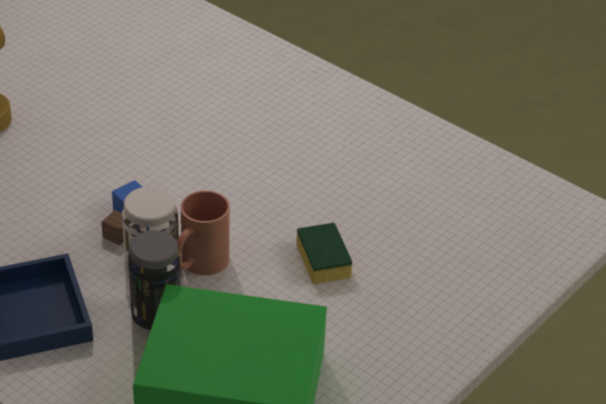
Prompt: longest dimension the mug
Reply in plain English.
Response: The overall length of the mug works out to 0.12m.

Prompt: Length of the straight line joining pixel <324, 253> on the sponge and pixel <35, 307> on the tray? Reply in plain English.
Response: From pixel <324, 253> on the sponge to pixel <35, 307> on the tray it is 0.4m.

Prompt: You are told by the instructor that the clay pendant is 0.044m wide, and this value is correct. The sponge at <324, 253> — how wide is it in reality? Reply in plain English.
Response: The true width of the sponge at <324, 253> is 0.06m.

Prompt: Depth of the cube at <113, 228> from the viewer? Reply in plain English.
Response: The scene depth at the cube at <113, 228> is 2.06m.

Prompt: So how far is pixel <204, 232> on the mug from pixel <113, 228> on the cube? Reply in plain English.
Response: The straight-line distance between pixel <204, 232> on the mug and pixel <113, 228> on the cube is 0.16m.

